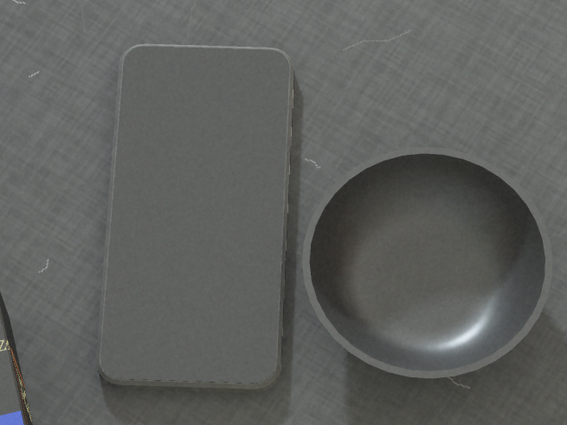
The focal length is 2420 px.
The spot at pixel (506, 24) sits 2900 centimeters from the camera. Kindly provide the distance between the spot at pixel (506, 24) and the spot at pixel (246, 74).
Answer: 11.7 centimeters
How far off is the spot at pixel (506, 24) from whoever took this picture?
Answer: About 105.6 centimeters, going by the photo. Is 2900 centimeters a typo?
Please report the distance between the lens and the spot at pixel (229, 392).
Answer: 99.1 centimeters
